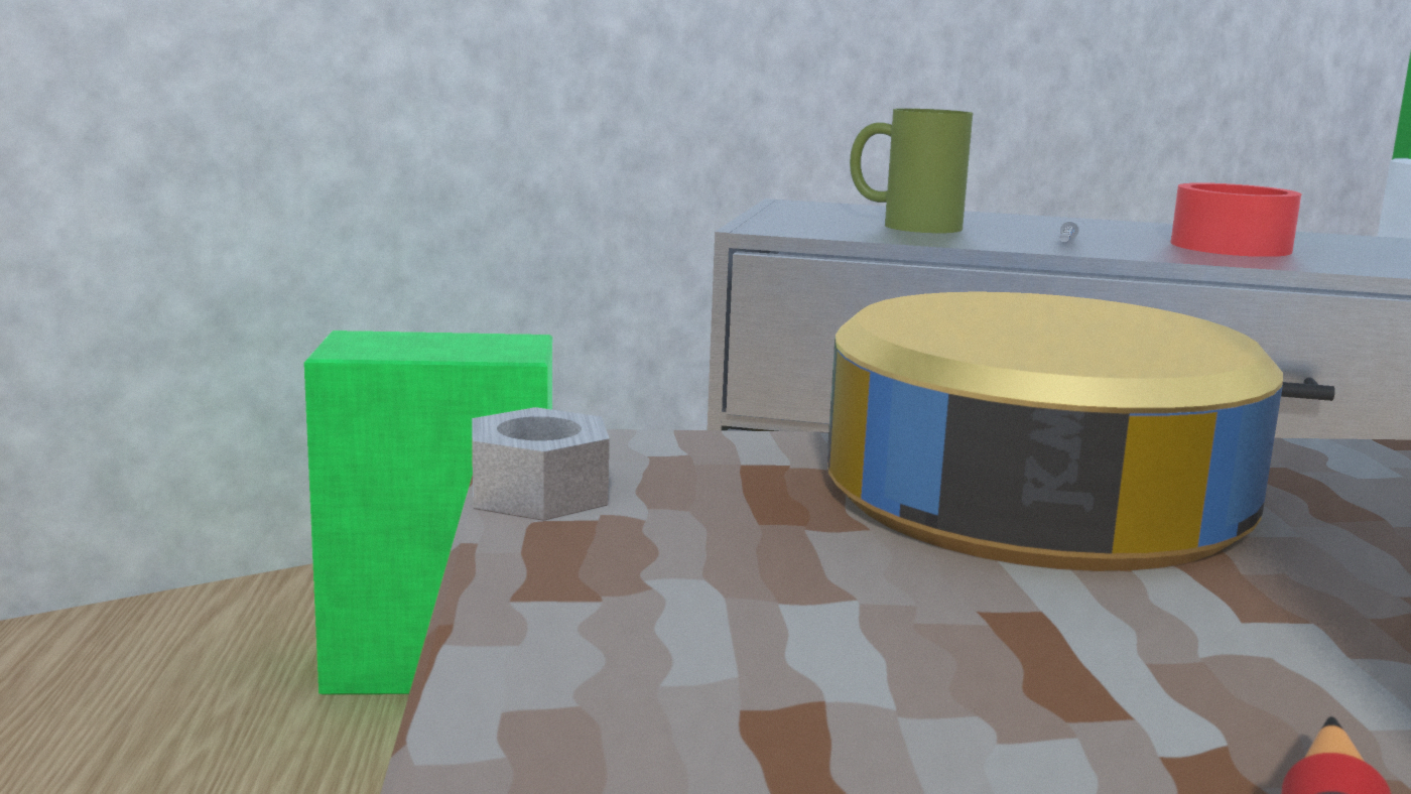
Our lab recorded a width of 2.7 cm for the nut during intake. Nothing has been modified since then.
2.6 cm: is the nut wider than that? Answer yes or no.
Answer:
Yes
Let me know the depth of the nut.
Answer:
26 cm.
